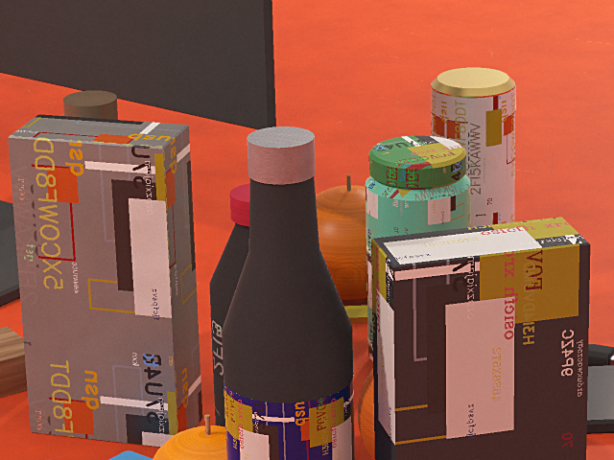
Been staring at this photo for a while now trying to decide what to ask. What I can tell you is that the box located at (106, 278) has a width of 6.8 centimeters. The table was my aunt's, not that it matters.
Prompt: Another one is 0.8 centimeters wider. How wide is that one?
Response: 7.6 centimeters

